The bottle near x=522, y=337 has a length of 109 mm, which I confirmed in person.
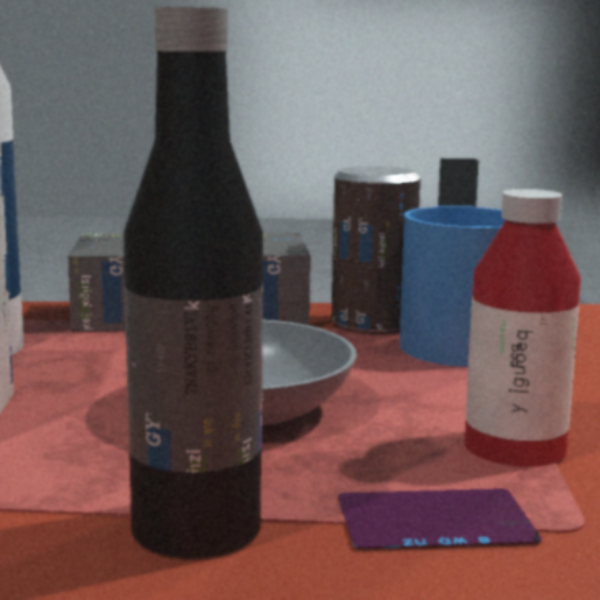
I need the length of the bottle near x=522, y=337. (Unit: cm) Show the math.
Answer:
Physical size = 10.9 cm (from the question)
Answer: 10.9 cm
